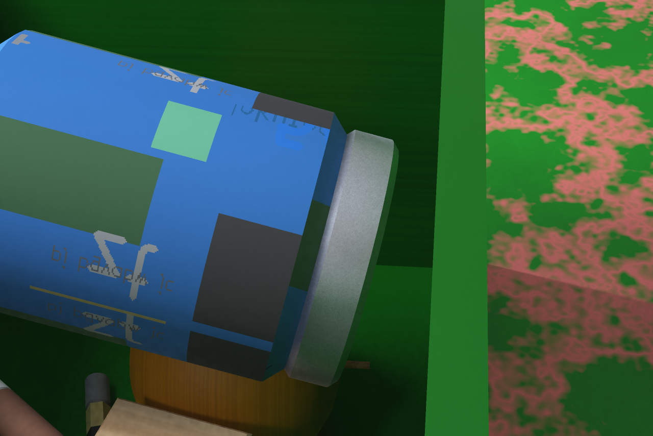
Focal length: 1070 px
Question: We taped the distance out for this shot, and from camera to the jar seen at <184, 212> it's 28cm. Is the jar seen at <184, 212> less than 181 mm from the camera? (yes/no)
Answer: No

